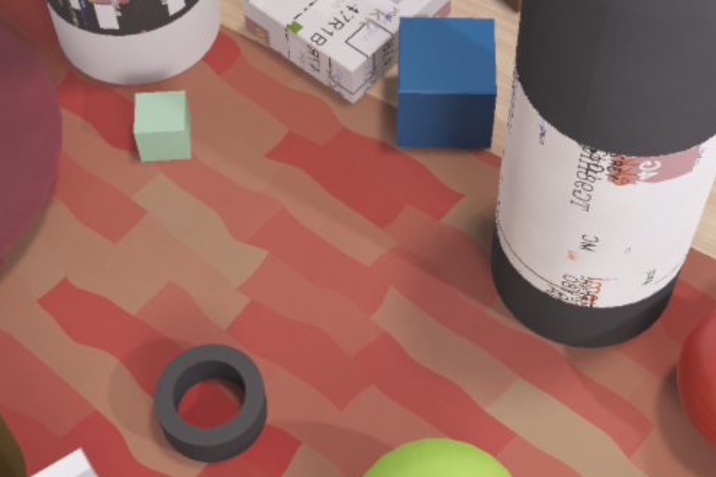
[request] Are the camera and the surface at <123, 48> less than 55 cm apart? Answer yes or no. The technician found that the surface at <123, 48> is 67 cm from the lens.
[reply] no
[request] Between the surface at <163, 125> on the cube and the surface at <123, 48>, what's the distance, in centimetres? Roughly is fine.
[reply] 5 cm
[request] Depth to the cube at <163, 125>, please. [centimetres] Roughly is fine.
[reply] 65 cm
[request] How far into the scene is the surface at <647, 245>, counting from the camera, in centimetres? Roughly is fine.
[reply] 54 cm
